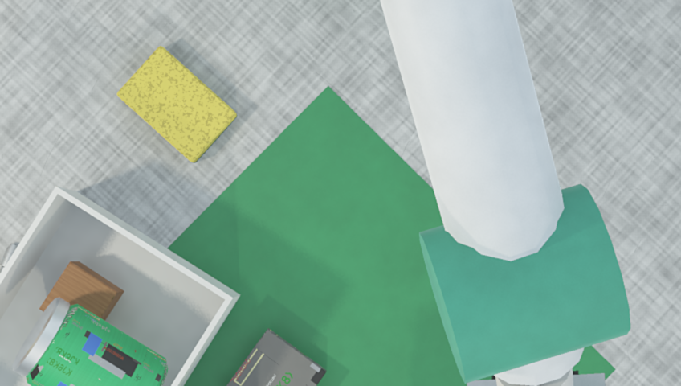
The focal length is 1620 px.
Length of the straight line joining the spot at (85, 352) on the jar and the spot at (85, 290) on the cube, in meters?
0.1 meters
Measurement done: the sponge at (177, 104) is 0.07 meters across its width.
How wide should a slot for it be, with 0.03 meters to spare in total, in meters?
0.1 meters
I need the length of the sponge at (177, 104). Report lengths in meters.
0.11 meters
